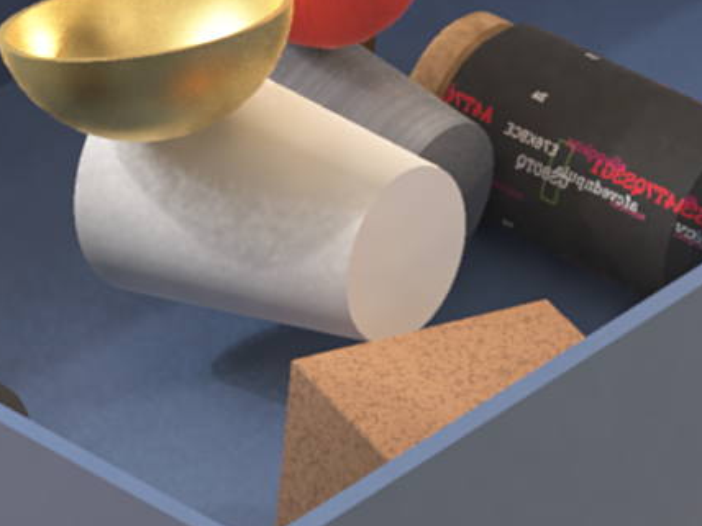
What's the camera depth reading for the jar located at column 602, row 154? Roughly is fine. 173 cm or so.
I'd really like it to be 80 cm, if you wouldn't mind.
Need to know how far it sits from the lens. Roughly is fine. 173 cm.
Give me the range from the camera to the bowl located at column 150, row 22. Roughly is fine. 166 cm or so.
